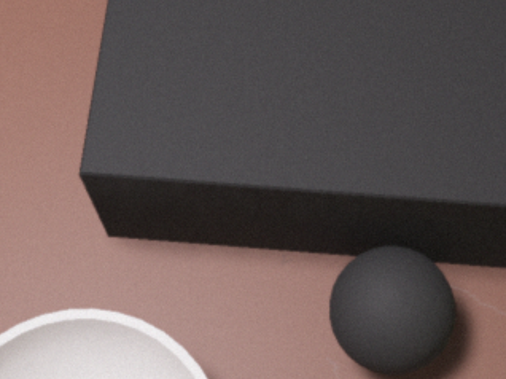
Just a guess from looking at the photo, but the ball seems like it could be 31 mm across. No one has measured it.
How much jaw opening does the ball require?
41 mm
